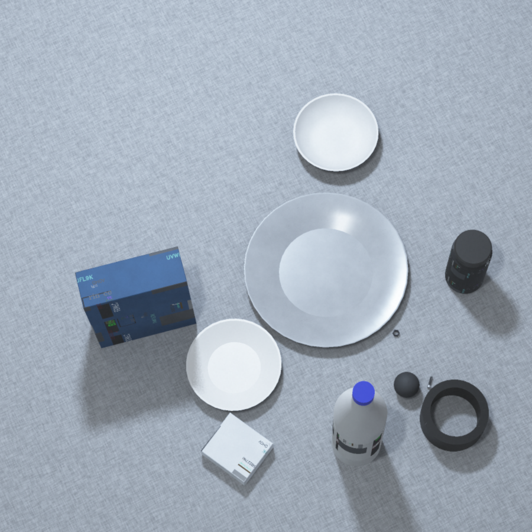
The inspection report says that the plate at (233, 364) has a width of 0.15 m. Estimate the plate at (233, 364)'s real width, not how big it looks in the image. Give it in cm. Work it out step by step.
Actual span = 15.0 cm (your figure)
So the width is 15.0 cm.
